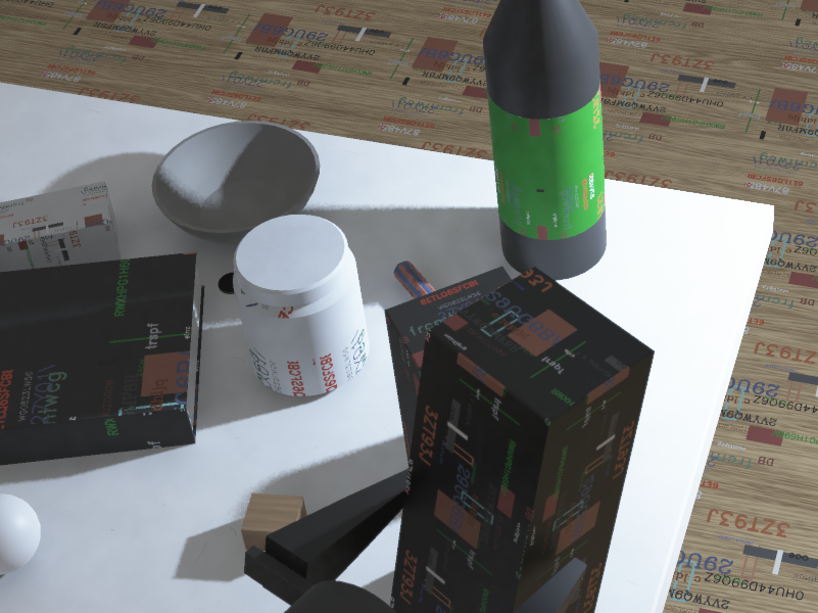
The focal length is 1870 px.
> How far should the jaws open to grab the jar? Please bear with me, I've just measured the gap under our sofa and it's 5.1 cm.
7.8 cm.
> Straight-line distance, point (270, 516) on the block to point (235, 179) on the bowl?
33.4 cm.
